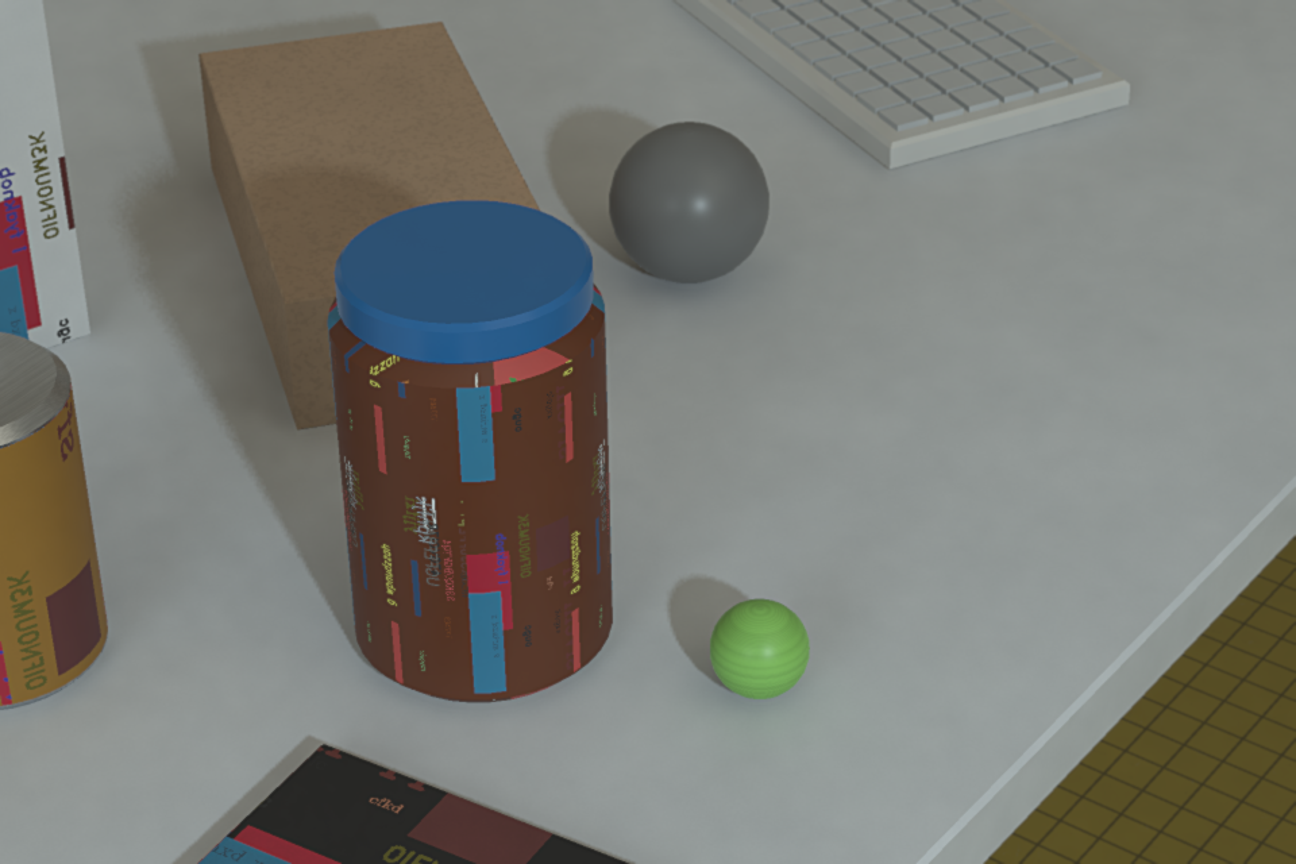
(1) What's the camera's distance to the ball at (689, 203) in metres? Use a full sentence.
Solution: The z-distance from the camera to the ball at (689, 203) is 1.127 m.
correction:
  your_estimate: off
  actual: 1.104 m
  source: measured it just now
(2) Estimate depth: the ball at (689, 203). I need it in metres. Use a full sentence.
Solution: The range from the camera to the ball at (689, 203) is 1.104 m.
